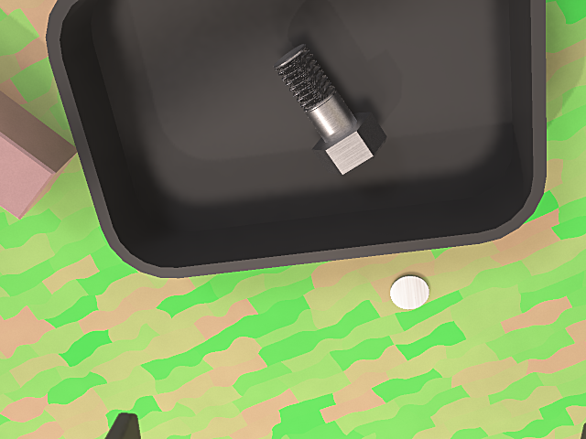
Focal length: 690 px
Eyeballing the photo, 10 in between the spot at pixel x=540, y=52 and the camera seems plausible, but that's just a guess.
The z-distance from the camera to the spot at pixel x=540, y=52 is 12 in.
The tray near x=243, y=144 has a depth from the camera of 15 in.
